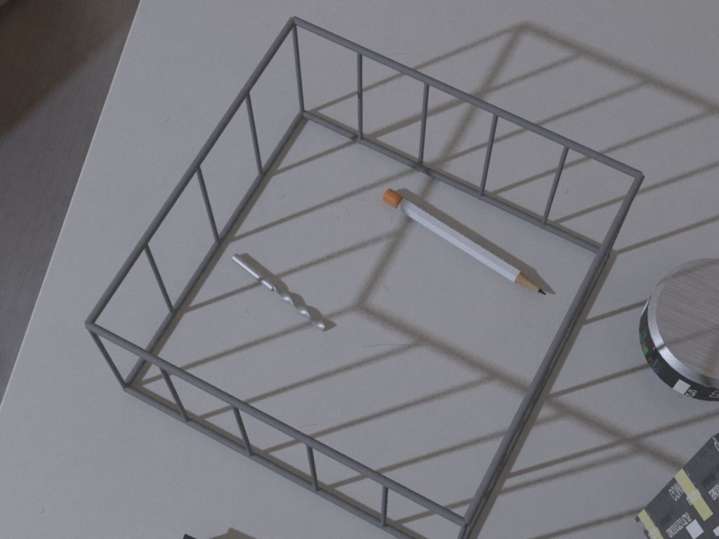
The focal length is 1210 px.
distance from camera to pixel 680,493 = 628 mm
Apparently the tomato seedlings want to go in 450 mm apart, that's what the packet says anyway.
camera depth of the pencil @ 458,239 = 784 mm
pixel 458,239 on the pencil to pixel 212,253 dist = 161 mm
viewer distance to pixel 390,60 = 716 mm
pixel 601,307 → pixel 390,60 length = 210 mm
